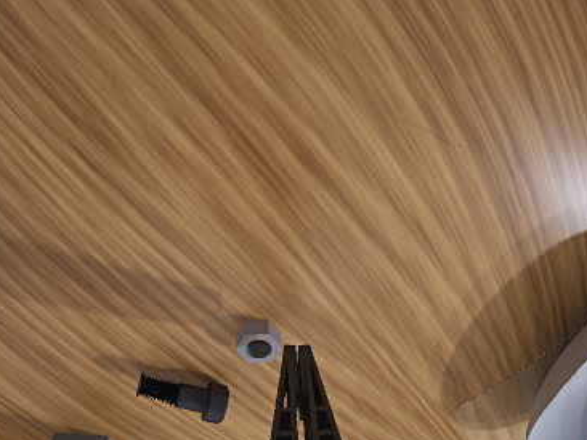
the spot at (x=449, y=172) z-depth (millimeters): 132
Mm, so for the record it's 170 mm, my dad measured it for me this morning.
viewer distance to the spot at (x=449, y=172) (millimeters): 170
